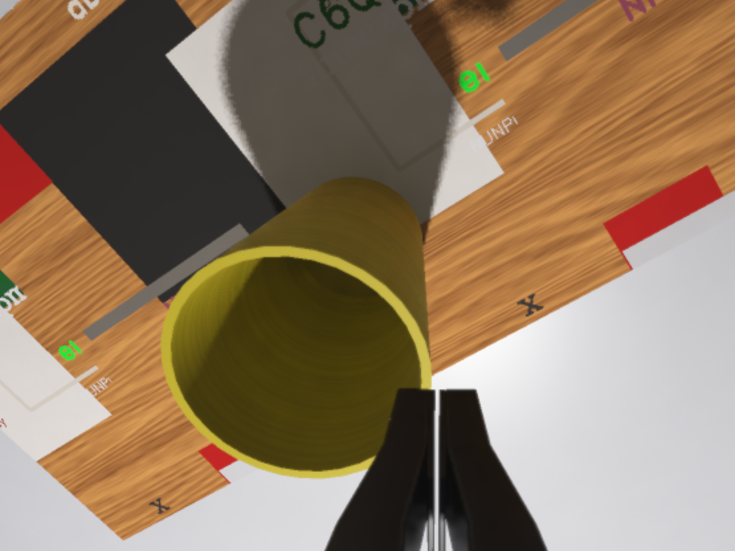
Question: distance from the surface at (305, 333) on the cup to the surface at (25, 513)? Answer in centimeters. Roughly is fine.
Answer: My estimate is 23 centimetres.

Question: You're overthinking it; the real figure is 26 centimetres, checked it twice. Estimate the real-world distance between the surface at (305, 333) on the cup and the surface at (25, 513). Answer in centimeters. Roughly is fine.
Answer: According to the information above, 26 centimetres.

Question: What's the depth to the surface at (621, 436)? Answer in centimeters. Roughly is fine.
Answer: The depth is 36 centimetres.

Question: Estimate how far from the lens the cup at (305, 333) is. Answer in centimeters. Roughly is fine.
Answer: 31 centimetres from the camera.

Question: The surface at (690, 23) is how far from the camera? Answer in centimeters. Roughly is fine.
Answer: 27 centimetres from the camera.

